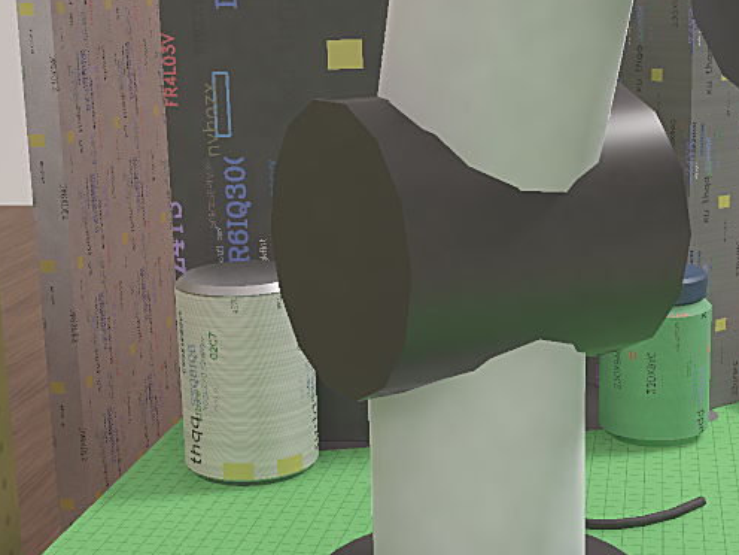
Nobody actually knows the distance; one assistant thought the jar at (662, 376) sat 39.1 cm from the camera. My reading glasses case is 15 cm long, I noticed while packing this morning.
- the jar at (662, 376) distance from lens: 79.1 cm
